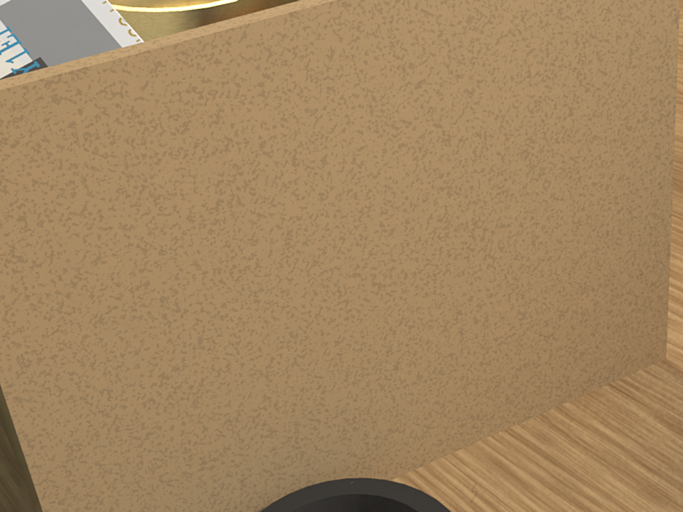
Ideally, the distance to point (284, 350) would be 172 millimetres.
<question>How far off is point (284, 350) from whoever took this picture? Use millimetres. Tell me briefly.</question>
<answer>Depth: 443 millimetres.</answer>
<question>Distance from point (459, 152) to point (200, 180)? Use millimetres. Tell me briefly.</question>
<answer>Looks like 108 millimetres.</answer>
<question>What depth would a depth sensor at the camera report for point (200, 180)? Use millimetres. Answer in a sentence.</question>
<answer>It's roughly 395 millimetres from the lens.</answer>
